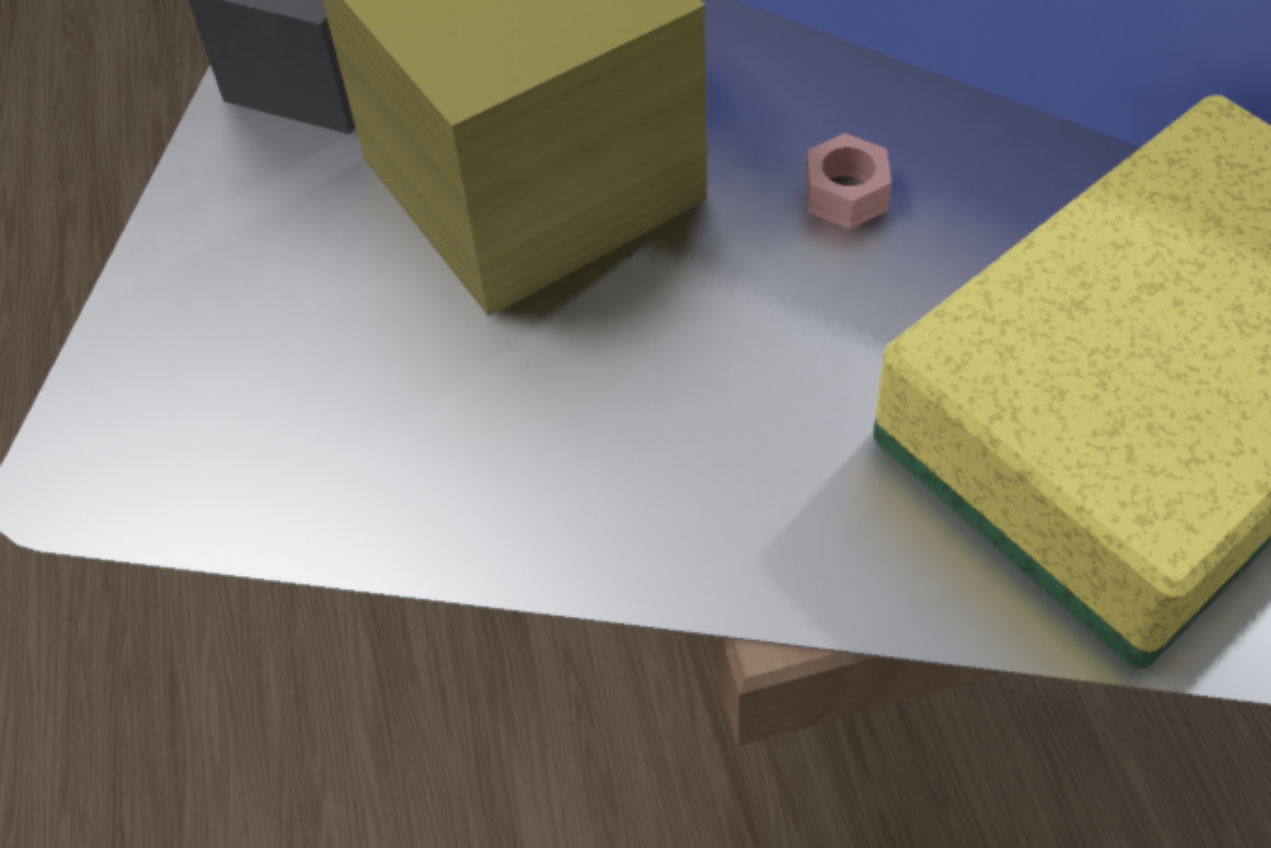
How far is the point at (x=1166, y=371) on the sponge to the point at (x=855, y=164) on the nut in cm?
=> 10.1
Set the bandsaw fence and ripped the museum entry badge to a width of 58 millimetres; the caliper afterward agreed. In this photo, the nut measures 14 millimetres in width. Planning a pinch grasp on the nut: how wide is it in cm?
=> 1.4
